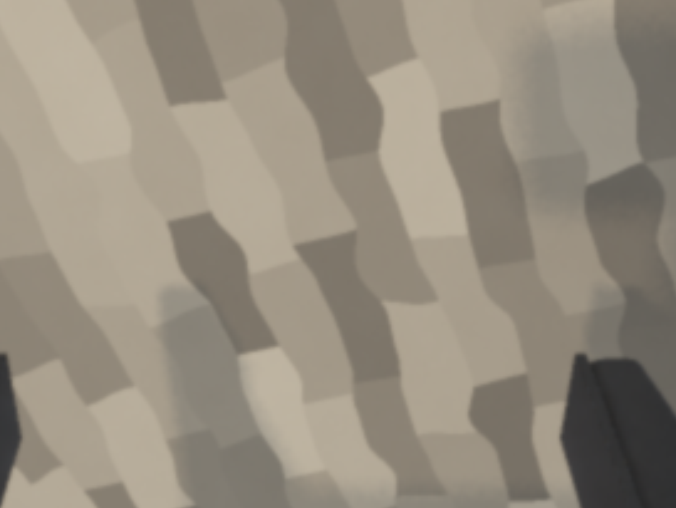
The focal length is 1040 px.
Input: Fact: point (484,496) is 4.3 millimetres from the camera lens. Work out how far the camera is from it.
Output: 4.3 millimetres can't be right. It looks like about 242 millimetres.
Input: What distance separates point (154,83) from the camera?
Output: About 181 millimetres.
